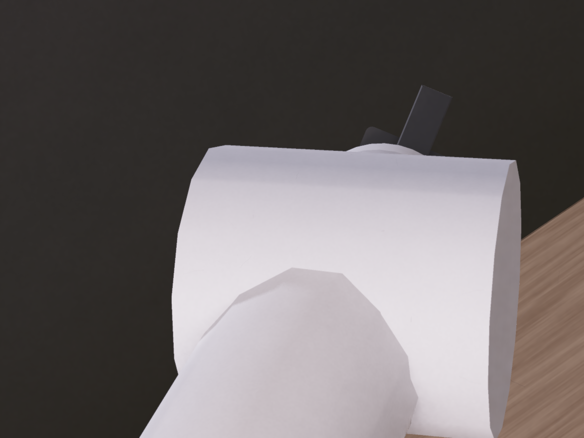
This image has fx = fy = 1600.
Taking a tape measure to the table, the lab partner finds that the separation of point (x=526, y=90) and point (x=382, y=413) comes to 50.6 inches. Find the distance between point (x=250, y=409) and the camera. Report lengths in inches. 17.8 inches
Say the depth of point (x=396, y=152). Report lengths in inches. 27.2 inches
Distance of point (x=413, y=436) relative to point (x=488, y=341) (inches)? 28.4 inches
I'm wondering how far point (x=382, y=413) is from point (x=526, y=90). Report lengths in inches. 50.6 inches
